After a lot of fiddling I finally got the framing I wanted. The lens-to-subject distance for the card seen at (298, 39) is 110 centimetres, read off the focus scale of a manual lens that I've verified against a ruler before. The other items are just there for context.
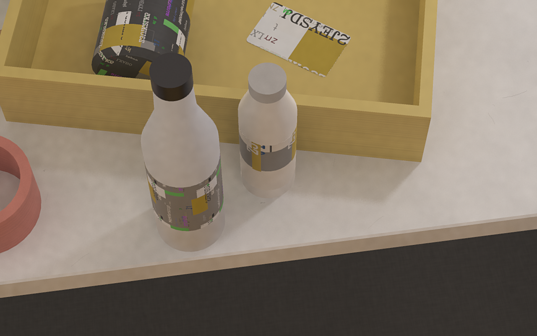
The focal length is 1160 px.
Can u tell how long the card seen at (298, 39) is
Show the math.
Distance from the camera ≈ 110.0 cm, as given
Opposite edges: (259, 21), (338, 57)
Size in pixels = sqrt((338 - 259)^2 + (57 - 21)^2) = 87 px
Physical size = distance from the camera * size in pixels / focal length = 110.0 * 87 / 1160 = 8.2 cm
